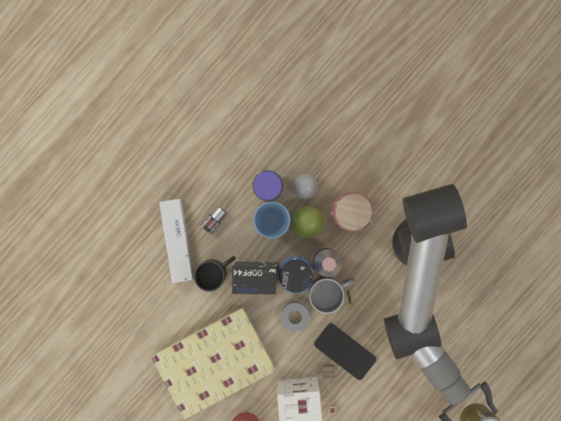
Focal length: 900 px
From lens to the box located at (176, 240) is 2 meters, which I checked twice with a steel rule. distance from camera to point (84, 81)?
2.04 meters.
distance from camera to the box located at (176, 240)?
2 meters.
